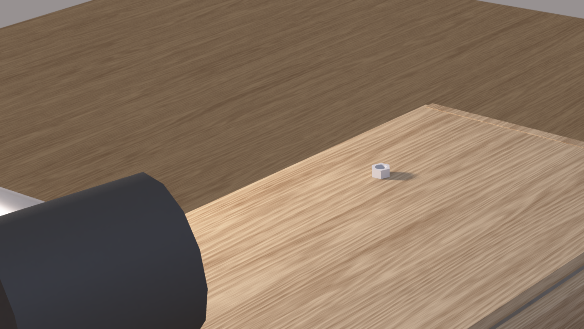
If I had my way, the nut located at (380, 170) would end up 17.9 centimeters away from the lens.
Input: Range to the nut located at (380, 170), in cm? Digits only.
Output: 93.9
